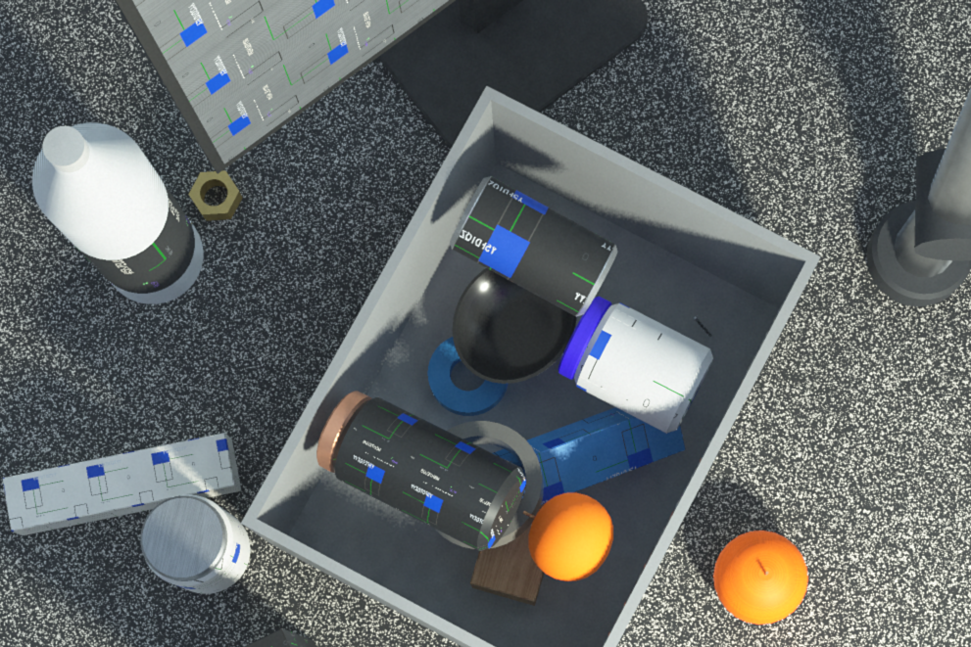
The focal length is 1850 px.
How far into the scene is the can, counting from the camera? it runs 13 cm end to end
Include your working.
Physical span = 13.0 cm (as stated)
Endpoints: (465, 209), (601, 283)
Apparent span = √((601 − 465)² + (283 − 209)²) = 155 px
Distance from the camera = focal length × physical span ÷ apparent span = 1850 × 13.0 ÷ 155 = 155.2 cm
